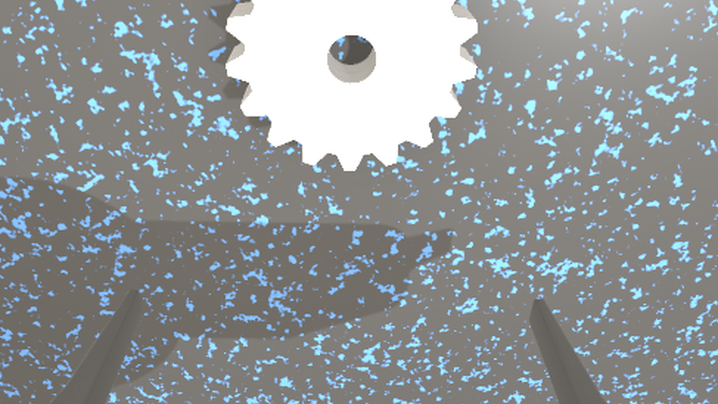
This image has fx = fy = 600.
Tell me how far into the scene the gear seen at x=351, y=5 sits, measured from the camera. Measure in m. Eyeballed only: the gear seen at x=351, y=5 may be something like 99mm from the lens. 0.131 m
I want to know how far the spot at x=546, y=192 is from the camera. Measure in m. 0.174 m
